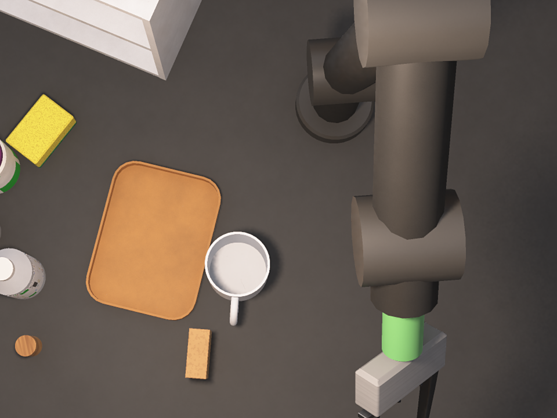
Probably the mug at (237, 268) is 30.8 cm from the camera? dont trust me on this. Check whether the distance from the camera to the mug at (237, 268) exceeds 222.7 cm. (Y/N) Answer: N
